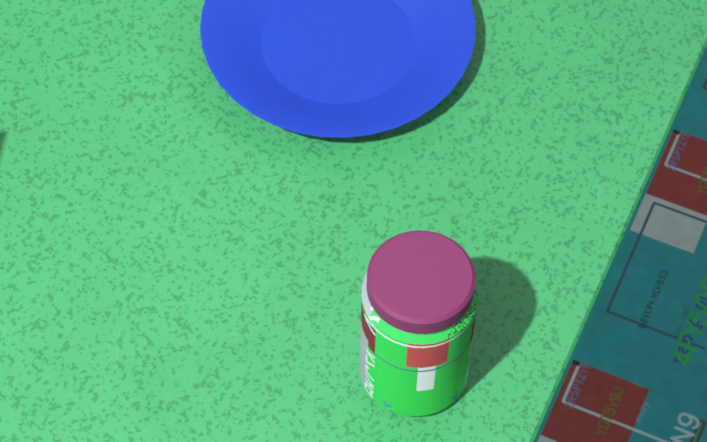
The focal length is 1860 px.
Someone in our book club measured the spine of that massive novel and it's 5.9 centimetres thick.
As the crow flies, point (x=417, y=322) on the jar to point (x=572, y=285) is 17.6 centimetres.
